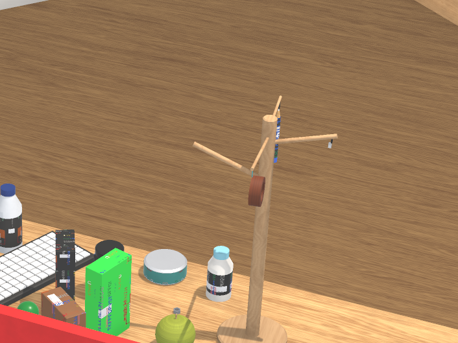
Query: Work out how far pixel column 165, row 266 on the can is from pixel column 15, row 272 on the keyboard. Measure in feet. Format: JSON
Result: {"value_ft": 1}
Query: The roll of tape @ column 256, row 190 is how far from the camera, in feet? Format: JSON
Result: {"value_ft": 8.6}
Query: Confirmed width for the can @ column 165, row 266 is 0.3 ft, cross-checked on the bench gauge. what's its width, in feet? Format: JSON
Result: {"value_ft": 0.3}
